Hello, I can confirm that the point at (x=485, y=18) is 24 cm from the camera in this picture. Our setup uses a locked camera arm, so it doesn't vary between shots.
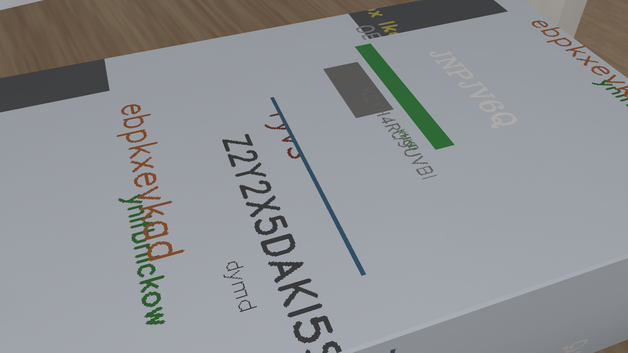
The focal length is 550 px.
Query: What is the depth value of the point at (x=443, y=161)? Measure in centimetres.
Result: 17.5 cm.
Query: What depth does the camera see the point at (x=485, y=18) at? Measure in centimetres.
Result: That's 24 cm.
